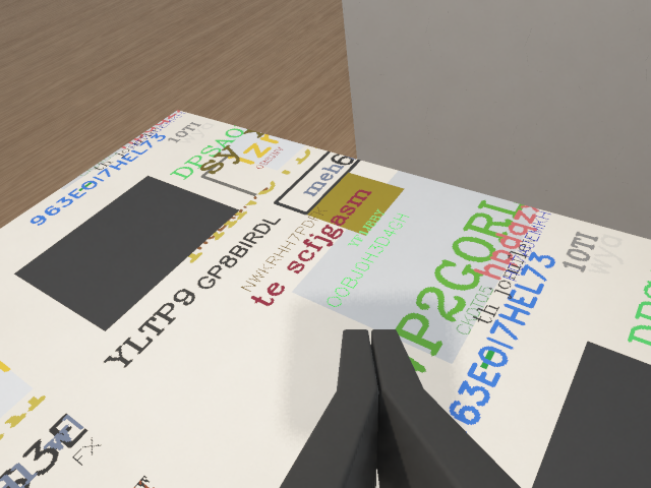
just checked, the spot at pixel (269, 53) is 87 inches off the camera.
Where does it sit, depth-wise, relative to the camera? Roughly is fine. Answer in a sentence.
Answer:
The scene depth at the spot at pixel (269, 53) is 87 inches.
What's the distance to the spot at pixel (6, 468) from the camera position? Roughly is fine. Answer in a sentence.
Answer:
Along the camera's viewing axis, the spot at pixel (6, 468) is 10 inches out.
